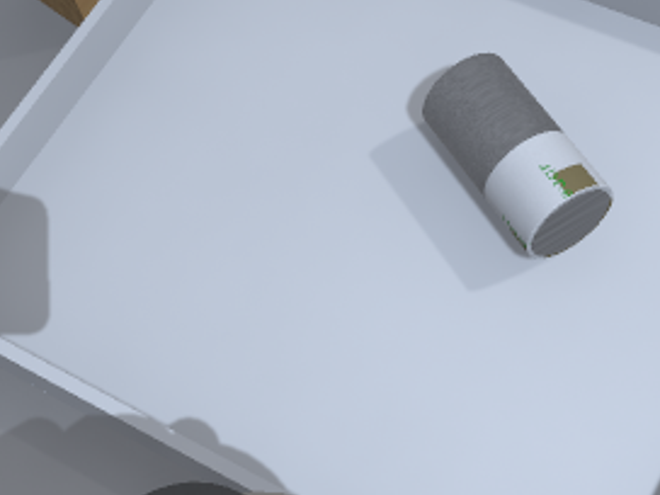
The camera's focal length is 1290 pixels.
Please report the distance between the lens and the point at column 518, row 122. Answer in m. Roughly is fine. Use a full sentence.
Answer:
The distance from the camera to the point at column 518, row 122 is 0.32 metres.
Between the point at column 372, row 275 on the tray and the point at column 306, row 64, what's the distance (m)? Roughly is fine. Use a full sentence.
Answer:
The point at column 372, row 275 on the tray and the point at column 306, row 64 are 0.07 metres apart.
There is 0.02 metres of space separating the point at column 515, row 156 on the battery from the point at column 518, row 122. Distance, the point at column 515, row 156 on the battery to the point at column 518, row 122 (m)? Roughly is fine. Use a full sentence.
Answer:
The straight-line distance between the point at column 515, row 156 on the battery and the point at column 518, row 122 is 0.02 metres.
